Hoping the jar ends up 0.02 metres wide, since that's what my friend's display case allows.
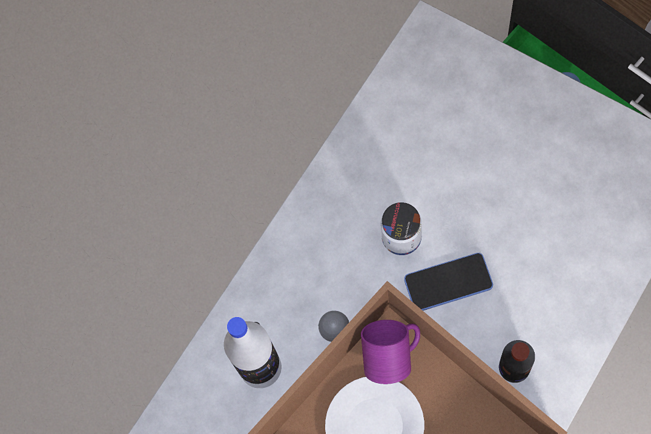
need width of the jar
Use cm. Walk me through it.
Distance from the camera ≈ 209.1 cm
Opposite edges: (381, 228), (421, 228)
Size in pixels = 421 - 381 = 40 px
Focal length ≈ 1170 px
Physical size = distance from the camera · size in pixels / focal length = 209.1 · 40 / 1170 = 7.1 cm
